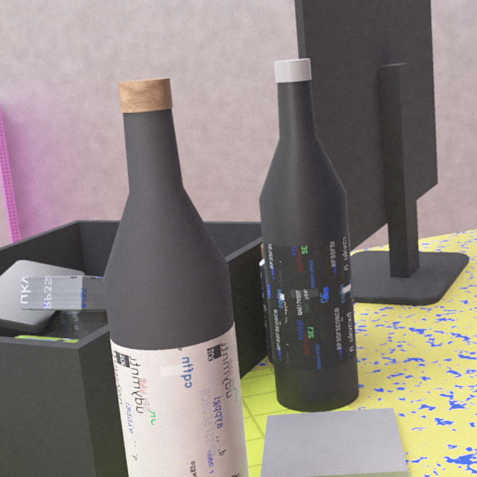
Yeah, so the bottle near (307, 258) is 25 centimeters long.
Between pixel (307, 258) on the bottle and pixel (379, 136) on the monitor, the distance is 32 centimeters.
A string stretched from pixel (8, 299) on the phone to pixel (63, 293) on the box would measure 7.9 centimeters.
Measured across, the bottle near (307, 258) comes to 6.1 centimeters.
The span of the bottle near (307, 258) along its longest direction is 25 centimeters.
